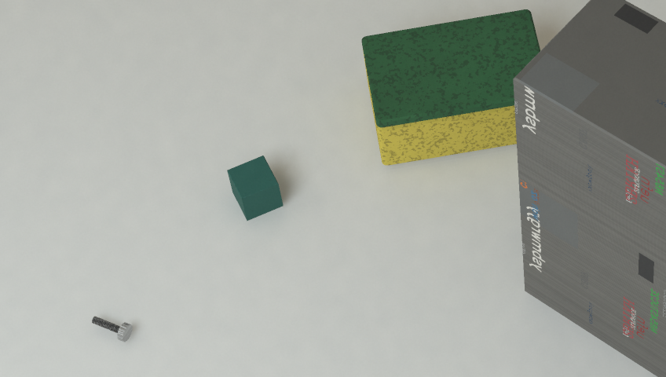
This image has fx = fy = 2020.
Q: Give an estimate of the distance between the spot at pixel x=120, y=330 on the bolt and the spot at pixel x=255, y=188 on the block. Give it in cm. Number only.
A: 10.3
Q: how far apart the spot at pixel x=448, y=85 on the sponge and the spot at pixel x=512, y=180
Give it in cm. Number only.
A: 6.2
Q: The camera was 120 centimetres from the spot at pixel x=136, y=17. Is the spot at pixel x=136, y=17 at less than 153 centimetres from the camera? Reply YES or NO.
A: YES.
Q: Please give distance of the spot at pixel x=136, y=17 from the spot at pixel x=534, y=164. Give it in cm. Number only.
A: 33.5
